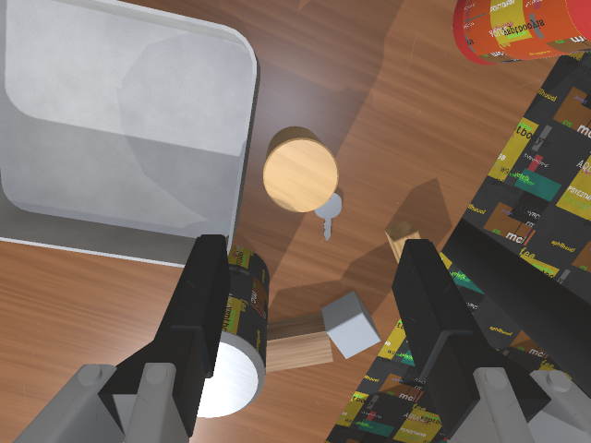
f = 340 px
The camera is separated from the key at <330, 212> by 12 inches.
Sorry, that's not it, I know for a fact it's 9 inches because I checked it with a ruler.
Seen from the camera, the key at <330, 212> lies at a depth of 9 inches.
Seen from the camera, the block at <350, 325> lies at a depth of 9 inches.
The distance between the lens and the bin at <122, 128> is 8 inches.
